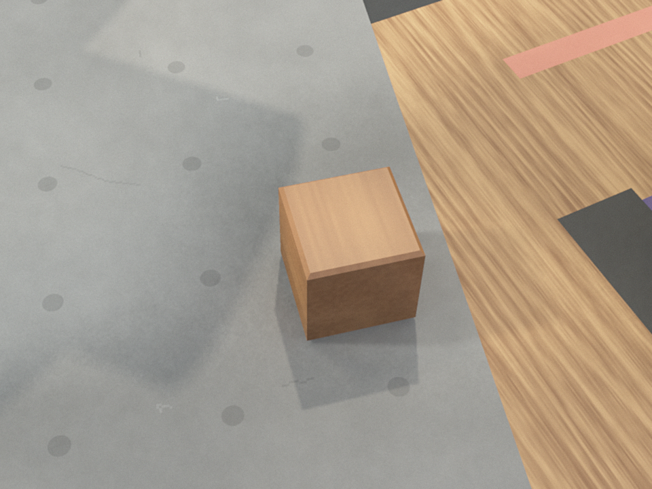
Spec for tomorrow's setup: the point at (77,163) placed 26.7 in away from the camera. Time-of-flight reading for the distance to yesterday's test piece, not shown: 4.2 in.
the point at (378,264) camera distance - 11 in
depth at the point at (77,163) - 13.5 in
